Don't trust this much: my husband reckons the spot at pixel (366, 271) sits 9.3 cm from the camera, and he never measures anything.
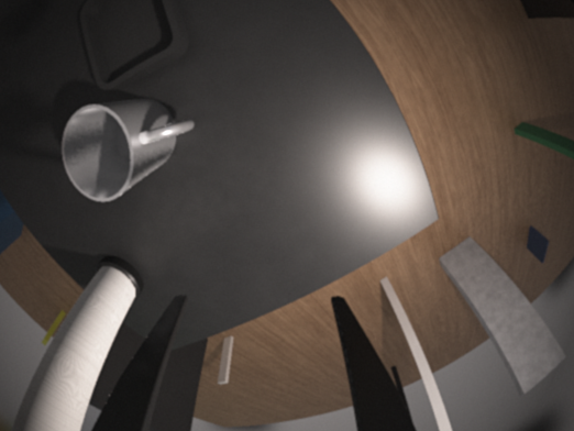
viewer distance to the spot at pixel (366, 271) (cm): 148.3
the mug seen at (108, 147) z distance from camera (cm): 20.3
